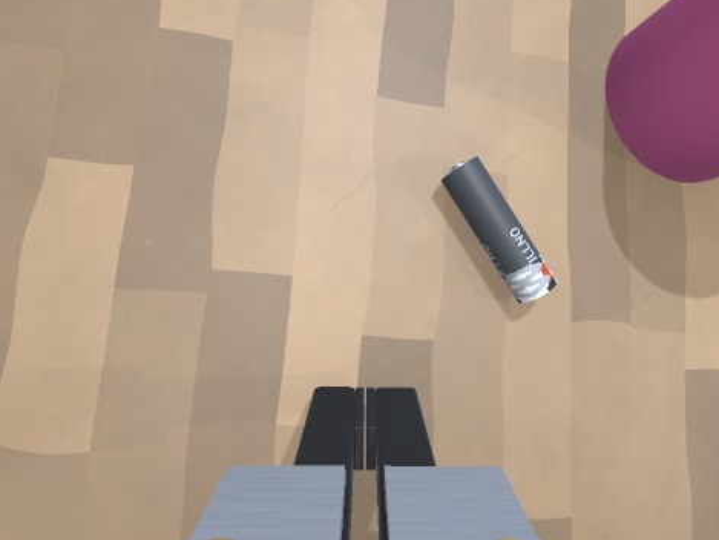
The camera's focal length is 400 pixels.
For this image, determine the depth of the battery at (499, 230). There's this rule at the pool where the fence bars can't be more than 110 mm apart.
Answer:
The z-distance from the camera to the battery at (499, 230) is 128 mm.
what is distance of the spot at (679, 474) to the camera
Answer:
The depth of the spot at (679, 474) is 146 mm.
